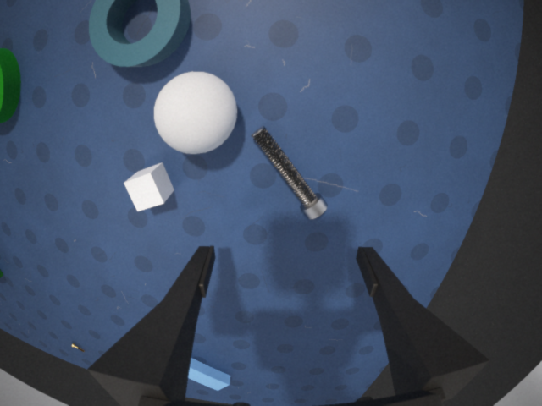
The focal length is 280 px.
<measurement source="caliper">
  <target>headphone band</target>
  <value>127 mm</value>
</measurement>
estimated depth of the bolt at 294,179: 161 mm
